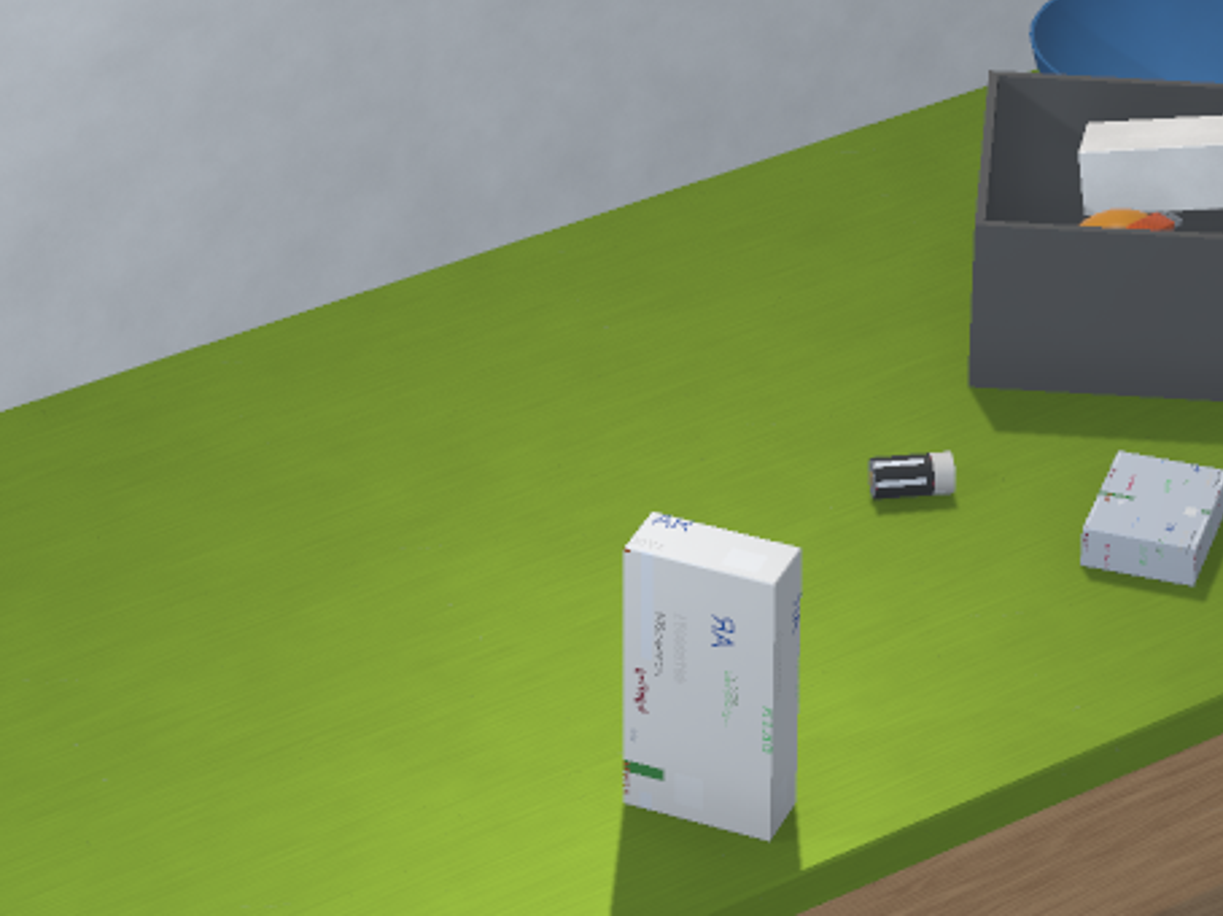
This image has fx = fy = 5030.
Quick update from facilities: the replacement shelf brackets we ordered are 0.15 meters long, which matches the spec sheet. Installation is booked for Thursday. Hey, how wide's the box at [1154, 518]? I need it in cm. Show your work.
Distance ≈ 303.4 cm
Endpoints: (1093, 506), (1215, 529)
Size in the image = √((1215 - 1093)² + (529 - 506)²) = 124 px
True size = distance × size in the image / focal length = 303.4 × 124 / 5030 = 7.5 cm
